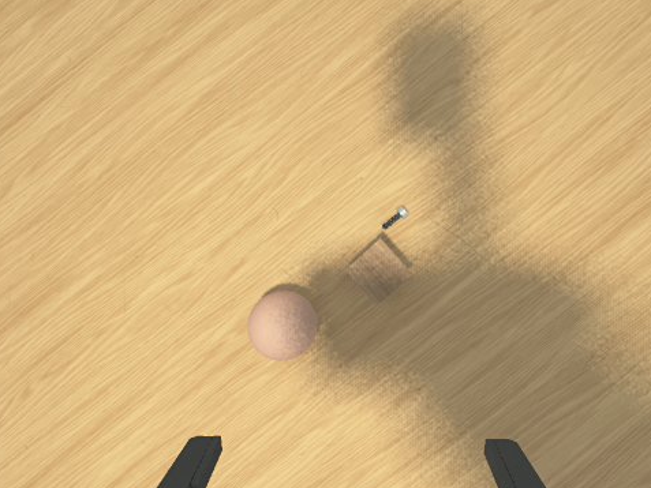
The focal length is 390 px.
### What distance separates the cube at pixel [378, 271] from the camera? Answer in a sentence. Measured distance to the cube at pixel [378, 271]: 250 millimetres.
The cube at pixel [378, 271] has a depth from the camera of 250 millimetres.

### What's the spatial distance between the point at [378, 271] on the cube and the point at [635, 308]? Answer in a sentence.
The straight-line distance between the point at [378, 271] on the cube and the point at [635, 308] is 191 millimetres.

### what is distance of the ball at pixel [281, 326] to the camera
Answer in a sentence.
The ball at pixel [281, 326] is at a depth of 241 millimetres.

